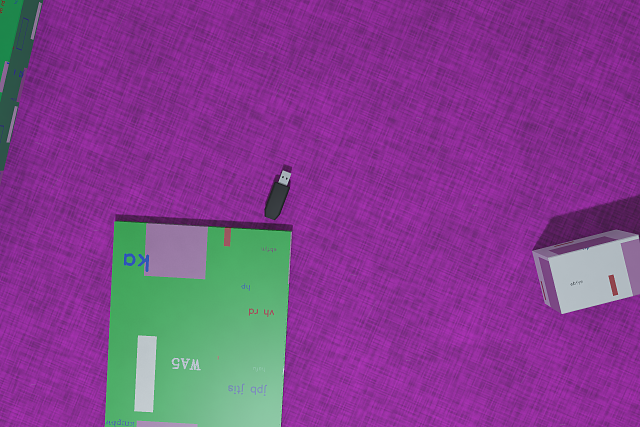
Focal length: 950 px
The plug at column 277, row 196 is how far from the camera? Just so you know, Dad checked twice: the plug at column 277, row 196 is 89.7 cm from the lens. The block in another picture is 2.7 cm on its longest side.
89.7 cm
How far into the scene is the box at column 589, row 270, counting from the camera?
84.9 cm
